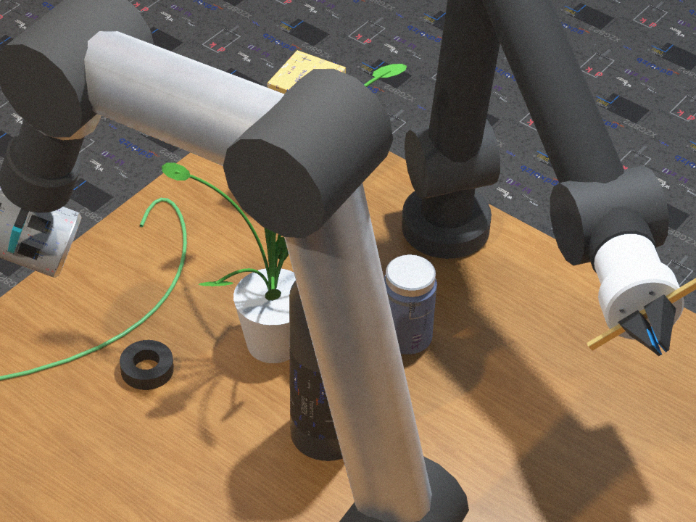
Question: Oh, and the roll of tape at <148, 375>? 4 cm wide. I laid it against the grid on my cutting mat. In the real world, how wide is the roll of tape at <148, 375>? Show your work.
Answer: Actual size = 4.0 cm (from the question)
So the width is 4.0 cm.
